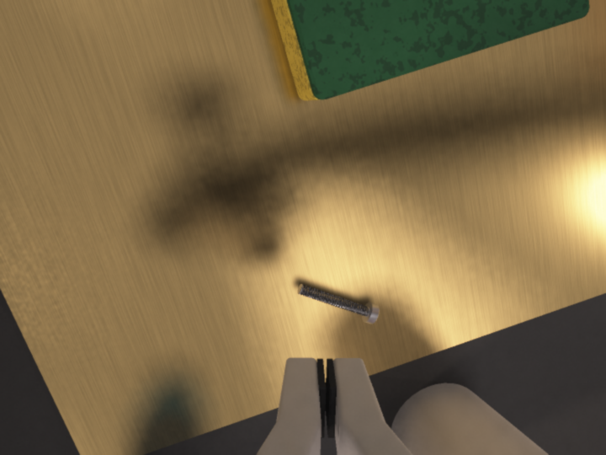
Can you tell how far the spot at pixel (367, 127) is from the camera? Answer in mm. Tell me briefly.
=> The depth of the spot at pixel (367, 127) is 203 millimeters.
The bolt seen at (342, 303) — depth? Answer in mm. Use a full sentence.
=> The camera is separated from the bolt seen at (342, 303) by 214 millimeters.
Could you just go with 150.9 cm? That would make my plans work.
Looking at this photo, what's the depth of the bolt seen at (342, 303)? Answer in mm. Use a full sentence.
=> The camera is separated from the bolt seen at (342, 303) by 214 millimeters.
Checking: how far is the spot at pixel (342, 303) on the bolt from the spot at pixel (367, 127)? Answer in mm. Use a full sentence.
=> Between the spot at pixel (342, 303) on the bolt and the spot at pixel (367, 127), the distance is 79 millimeters.
